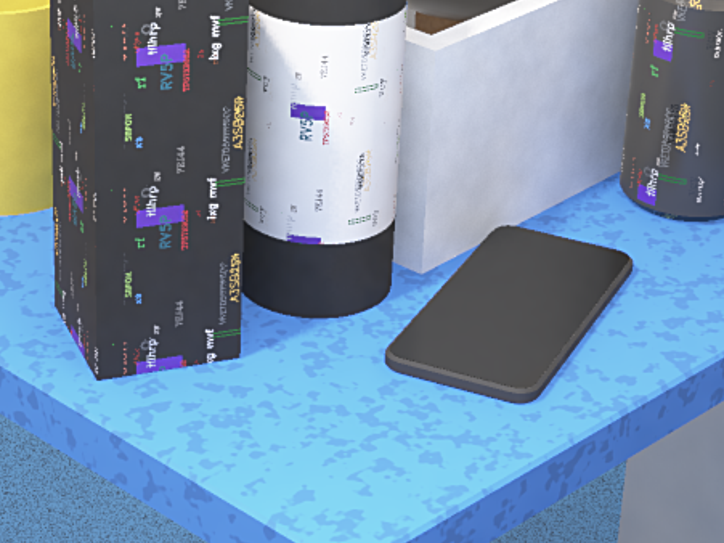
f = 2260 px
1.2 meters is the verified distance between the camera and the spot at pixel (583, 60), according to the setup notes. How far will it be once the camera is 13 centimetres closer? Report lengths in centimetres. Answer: It works out to 107 centimetres.
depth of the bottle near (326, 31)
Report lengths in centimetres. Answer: Depth: 103.3 centimetres.
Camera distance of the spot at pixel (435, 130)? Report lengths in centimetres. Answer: The camera is 111.6 centimetres from the spot at pixel (435, 130).
